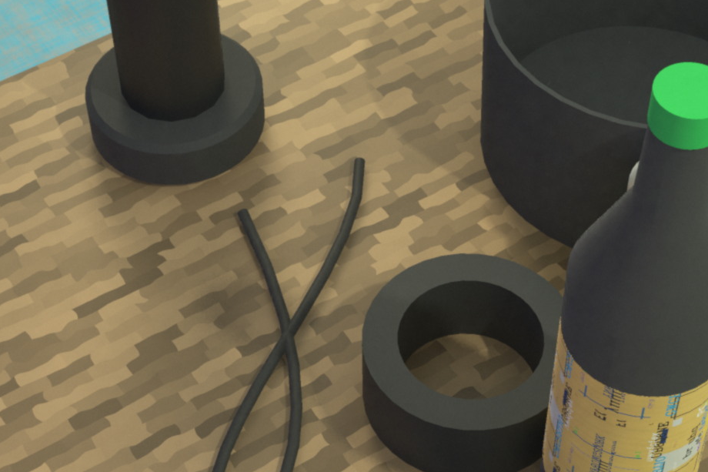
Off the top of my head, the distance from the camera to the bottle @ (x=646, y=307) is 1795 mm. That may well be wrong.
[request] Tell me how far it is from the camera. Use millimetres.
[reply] 723 mm.
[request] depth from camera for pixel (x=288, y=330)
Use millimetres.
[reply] 961 mm.
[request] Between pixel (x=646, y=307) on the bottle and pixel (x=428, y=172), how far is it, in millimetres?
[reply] 335 mm.
